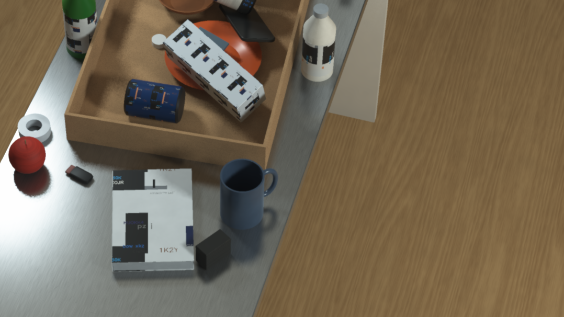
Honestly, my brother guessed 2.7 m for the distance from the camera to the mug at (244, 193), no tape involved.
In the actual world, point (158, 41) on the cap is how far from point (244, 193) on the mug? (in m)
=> 0.52
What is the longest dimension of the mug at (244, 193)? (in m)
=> 0.13
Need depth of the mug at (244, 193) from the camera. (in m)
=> 3.23
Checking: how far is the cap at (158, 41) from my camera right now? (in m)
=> 3.61
